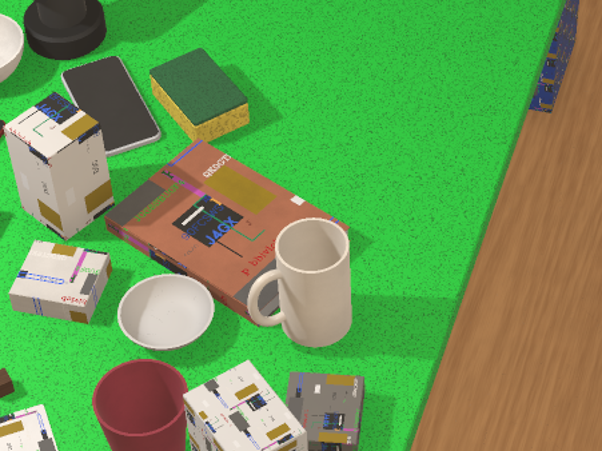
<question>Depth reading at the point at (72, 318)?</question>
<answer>The distance from the camera to the point at (72, 318) is 1.77 m.</answer>
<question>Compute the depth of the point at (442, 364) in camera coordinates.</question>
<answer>The camera sees the point at (442, 364) at a depth of 2.9 m.</answer>
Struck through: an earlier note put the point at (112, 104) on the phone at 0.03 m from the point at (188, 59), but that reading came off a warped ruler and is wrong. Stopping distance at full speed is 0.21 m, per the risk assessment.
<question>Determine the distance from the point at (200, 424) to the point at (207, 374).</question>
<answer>In the real scene, the point at (200, 424) and the point at (207, 374) are separated by 0.25 m, point to point.</answer>
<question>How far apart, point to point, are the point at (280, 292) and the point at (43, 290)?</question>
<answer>Measured point to point, the point at (280, 292) and the point at (43, 290) are 0.25 m apart.</answer>
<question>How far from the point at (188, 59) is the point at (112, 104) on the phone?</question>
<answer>The vector from the point at (112, 104) on the phone to the point at (188, 59) has a length of 0.1 m.</answer>
